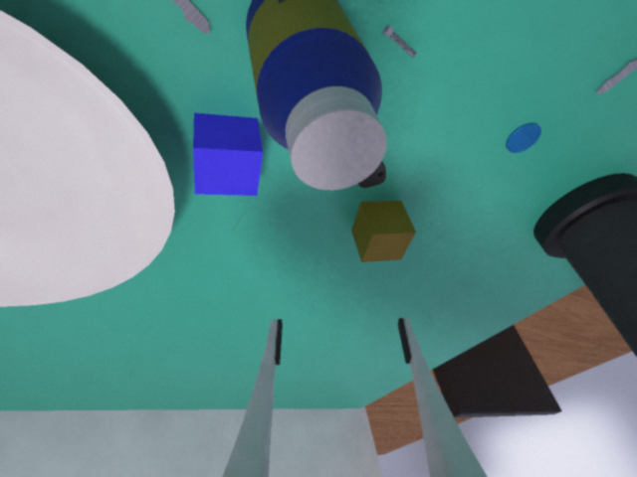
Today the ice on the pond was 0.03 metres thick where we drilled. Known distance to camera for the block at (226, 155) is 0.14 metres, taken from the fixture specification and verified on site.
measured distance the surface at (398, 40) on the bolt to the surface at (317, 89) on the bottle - 0.07 metres
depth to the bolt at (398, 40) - 0.14 metres
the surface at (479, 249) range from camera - 0.27 metres
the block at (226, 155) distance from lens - 0.14 metres
